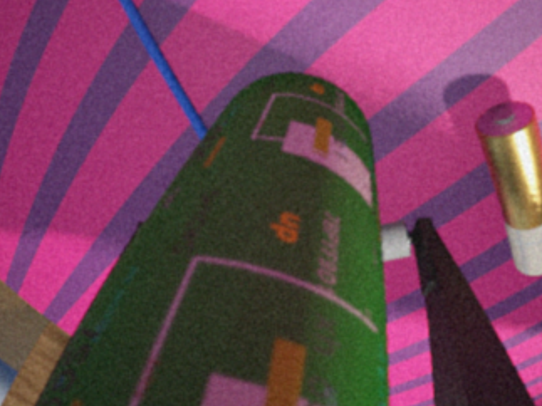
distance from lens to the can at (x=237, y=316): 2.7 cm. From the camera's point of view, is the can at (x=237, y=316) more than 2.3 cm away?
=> Yes.
